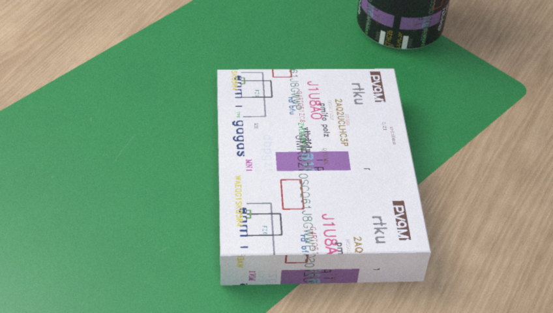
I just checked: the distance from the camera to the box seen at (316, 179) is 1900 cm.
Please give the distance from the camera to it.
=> 1900 cm can't be right. It looks like about 65 cm.
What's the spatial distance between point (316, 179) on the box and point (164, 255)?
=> 11.4 cm
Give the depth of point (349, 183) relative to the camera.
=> 64.9 cm
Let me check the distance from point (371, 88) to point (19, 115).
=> 26.5 cm
